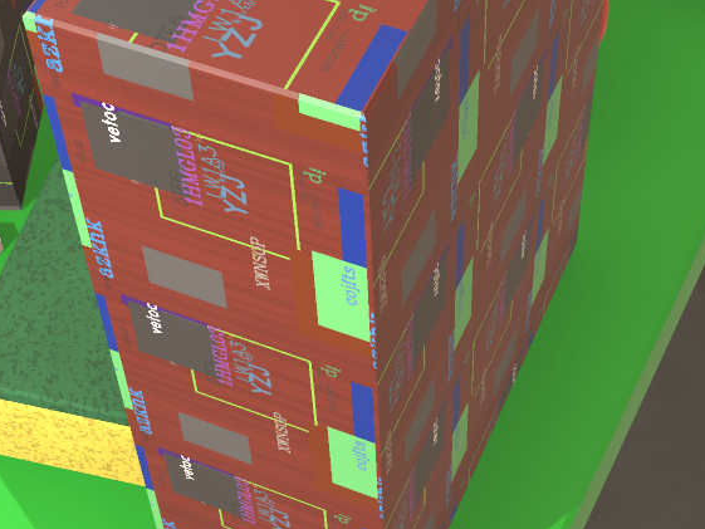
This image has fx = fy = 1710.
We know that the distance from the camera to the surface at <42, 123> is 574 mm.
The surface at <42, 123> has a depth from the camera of 574 mm.
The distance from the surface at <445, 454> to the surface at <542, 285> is 80 mm.
